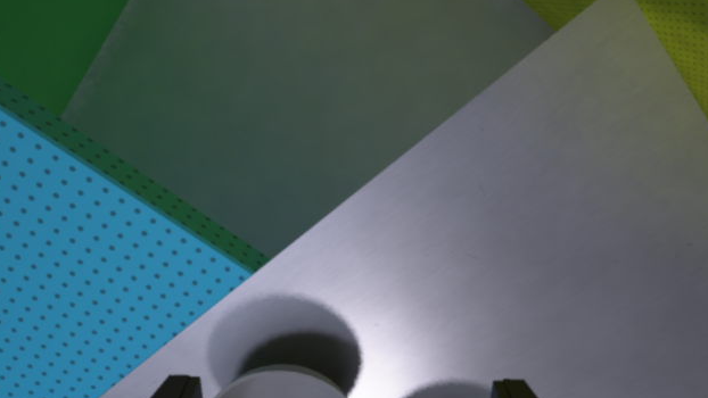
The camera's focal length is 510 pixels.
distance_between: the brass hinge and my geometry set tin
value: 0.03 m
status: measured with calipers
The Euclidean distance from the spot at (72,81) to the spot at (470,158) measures 0.929 m.
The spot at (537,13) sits 0.947 m from the camera.
